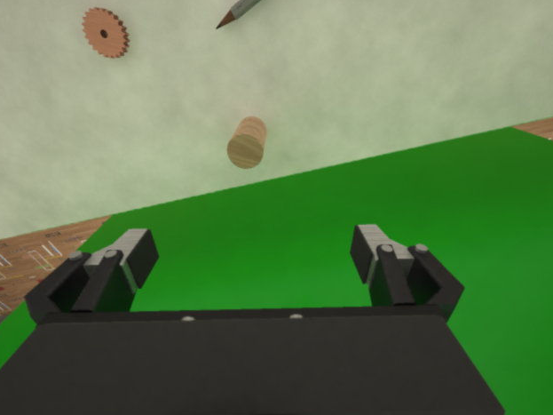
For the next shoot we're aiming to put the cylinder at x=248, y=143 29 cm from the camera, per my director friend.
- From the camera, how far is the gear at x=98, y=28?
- approximately 22.6 cm
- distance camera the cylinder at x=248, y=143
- approximately 21.9 cm
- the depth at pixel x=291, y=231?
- approximately 37.8 cm
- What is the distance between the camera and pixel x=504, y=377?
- approximately 17.7 cm
